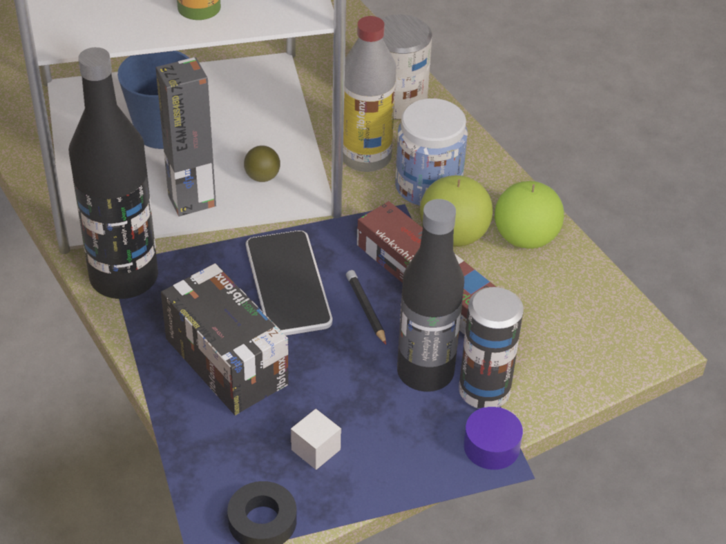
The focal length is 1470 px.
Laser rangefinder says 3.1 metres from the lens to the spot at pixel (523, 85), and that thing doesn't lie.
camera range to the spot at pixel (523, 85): 3.1 metres.
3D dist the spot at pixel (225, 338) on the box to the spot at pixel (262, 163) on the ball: 0.3 metres.
